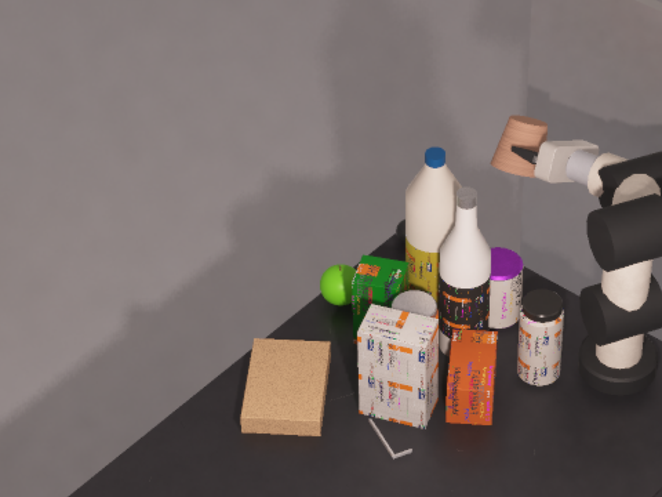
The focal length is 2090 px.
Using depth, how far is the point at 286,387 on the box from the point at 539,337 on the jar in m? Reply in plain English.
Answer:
About 0.38 m.
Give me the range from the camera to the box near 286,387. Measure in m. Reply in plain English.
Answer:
3.09 m.
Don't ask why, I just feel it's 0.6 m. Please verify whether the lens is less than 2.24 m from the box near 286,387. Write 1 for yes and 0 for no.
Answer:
0
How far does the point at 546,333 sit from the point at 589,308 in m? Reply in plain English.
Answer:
About 0.07 m, straight-line.
